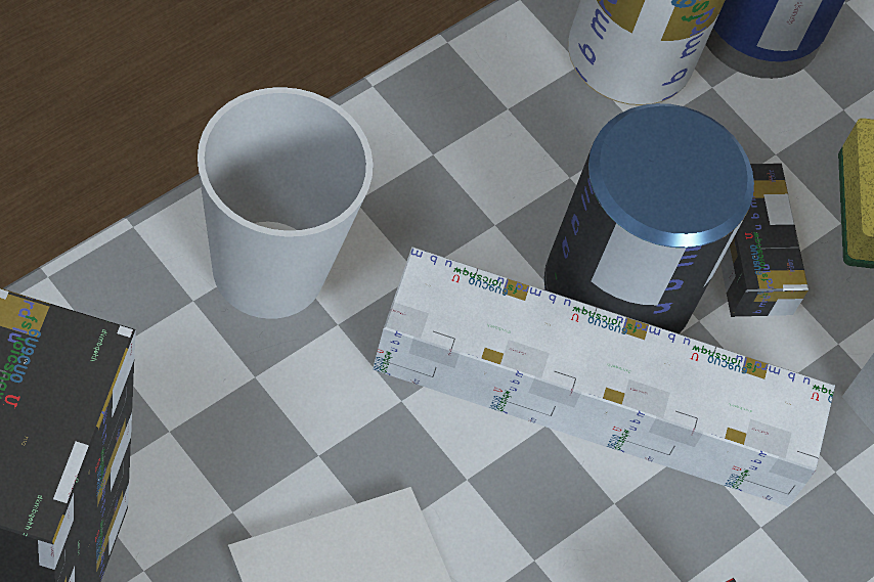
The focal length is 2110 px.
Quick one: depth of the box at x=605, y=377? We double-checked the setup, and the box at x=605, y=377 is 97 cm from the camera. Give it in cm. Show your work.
Distance = 97.0 cm (given)
No estimate is needed, so the answer is 97.0 cm.
